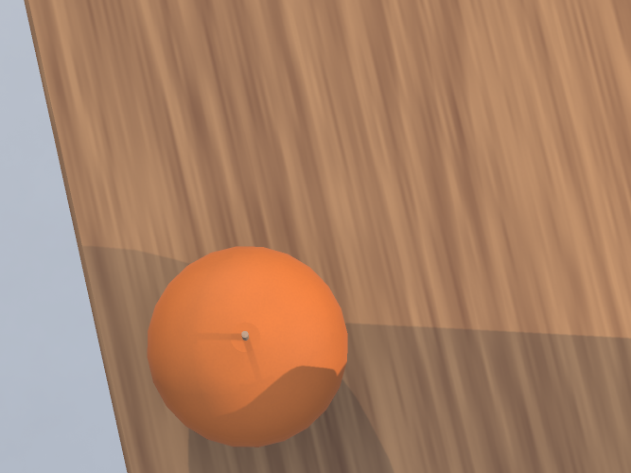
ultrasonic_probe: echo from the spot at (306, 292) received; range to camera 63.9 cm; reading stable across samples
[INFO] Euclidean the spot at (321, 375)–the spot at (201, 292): 4.2 cm
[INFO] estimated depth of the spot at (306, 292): 63.9 cm
